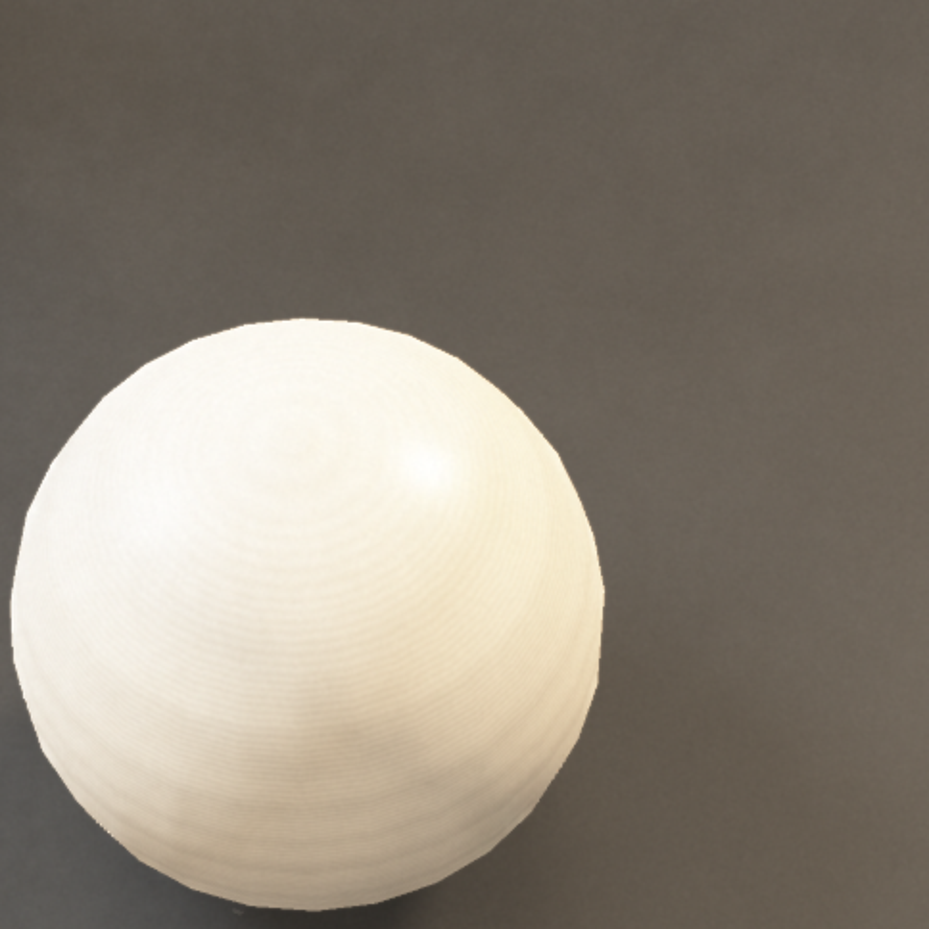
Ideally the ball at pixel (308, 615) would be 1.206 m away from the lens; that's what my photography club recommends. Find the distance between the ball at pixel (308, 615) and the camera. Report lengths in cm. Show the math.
True size: about 6.4 cm
Opposite edges: (27, 707), (586, 521)
Size in the image = sqrt((586 - 27)^2 + (707 - 521)^2) = 589 px
Focal length: about 2770 px
Depth = focal length * true size / size in the image = 2770 * 6.4 / 589 = 30.1 cm
